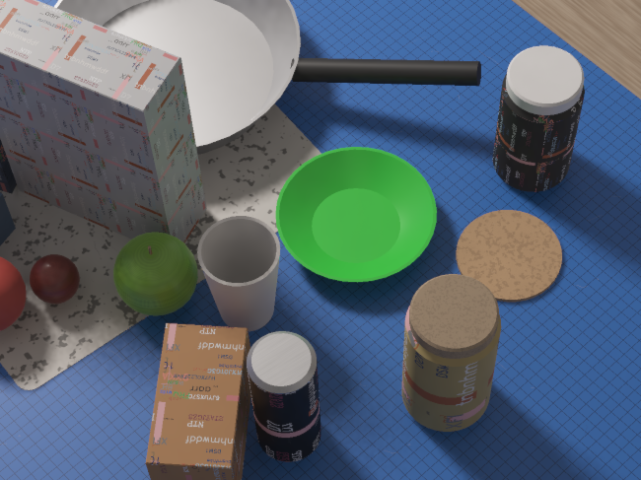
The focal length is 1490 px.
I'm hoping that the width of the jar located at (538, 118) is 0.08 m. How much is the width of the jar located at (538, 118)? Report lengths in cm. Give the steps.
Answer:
Depth: about 126.3 cm
Opposite edges: (499, 112), (577, 125)
Apparent span = sqrt((577 - 499)^2 + (125 - 112)^2) = 79 px
Actual span = depth * apparent span / focal length = 126.3 * 79 / 1490 = 6.7 cm
